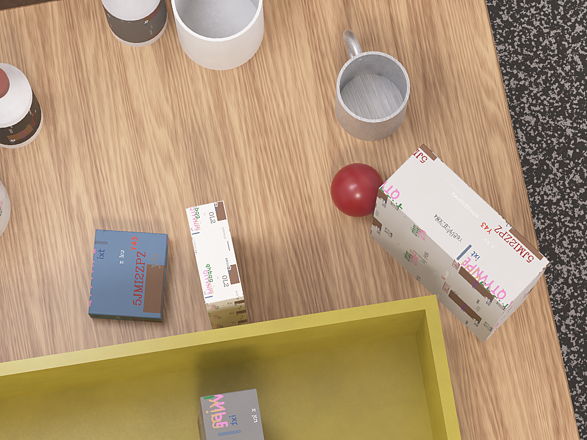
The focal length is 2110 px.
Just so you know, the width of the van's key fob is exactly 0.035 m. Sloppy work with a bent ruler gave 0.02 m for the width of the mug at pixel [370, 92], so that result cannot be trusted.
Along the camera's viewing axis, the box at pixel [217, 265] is 1.96 m out.
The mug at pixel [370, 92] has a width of 0.07 m.
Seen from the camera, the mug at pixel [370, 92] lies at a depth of 2.17 m.
